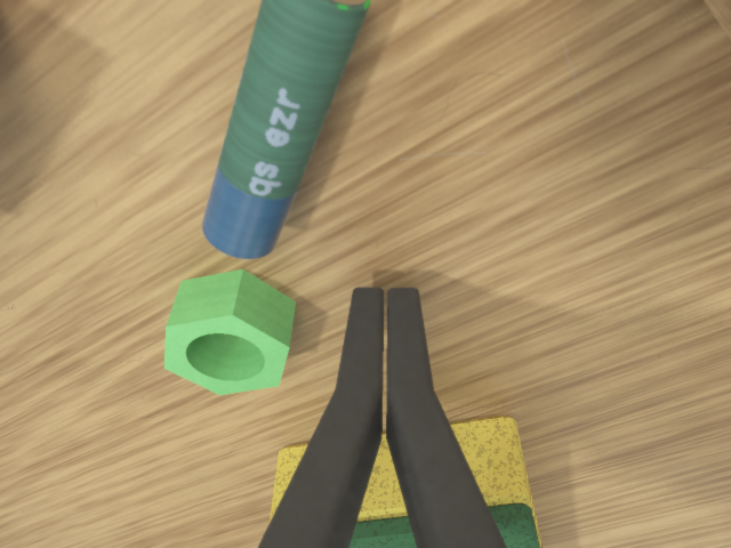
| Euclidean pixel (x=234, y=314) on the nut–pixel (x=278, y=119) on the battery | 0.048 metres |
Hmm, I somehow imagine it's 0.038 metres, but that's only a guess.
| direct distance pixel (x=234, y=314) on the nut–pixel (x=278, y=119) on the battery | 0.048 metres |
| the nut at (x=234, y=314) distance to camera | 0.125 metres |
